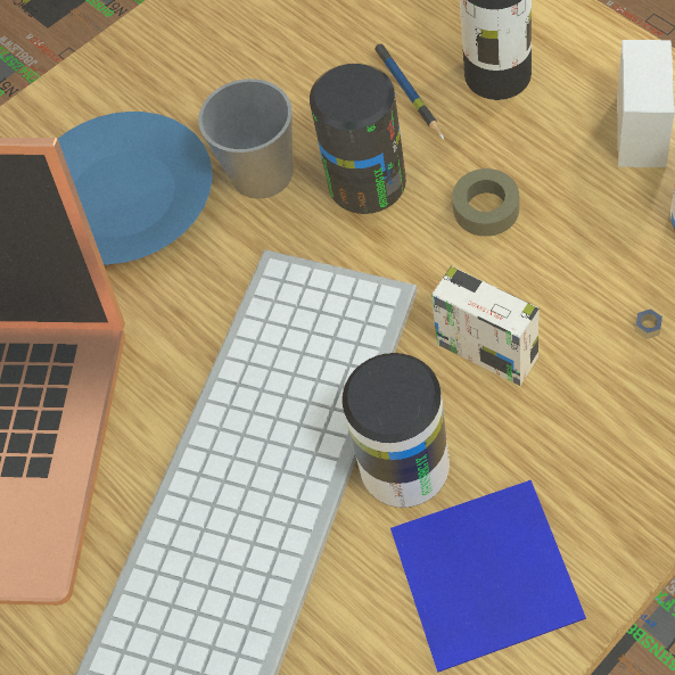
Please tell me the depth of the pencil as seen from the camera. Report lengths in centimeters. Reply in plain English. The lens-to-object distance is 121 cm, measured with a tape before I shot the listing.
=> Measured from the camera, the pencil is 121 centimeters away.
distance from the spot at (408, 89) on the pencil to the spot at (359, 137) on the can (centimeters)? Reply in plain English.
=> Measured in 3D, the distance from the spot at (408, 89) on the pencil to the spot at (359, 137) on the can is 17.3 centimeters.
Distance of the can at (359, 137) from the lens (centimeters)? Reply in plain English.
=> Measured from the camera, the can at (359, 137) is 105 centimeters away.
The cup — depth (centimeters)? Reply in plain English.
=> The depth of the cup is 116.1 centimeters.
